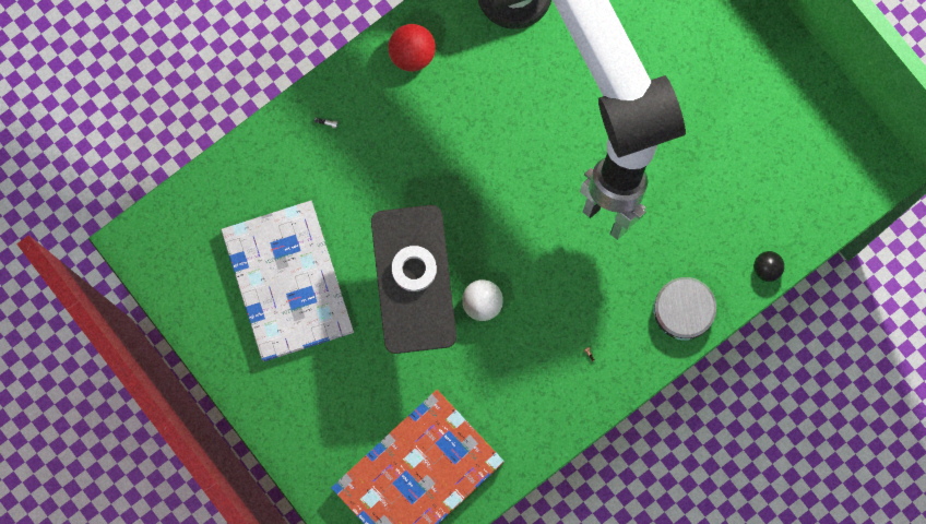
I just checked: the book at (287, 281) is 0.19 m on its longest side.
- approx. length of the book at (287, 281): 0.19 m
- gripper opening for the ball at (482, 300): 0.05 m
